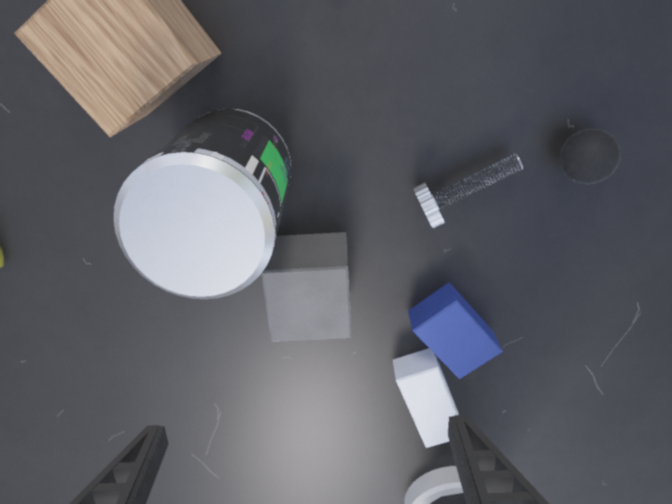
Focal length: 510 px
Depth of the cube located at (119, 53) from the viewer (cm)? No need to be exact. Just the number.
24
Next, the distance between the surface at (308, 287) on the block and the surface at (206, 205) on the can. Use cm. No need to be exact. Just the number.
10
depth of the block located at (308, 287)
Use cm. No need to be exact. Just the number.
31
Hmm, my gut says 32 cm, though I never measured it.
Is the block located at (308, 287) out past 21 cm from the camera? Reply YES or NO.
YES
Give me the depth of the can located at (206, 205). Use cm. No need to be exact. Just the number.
23
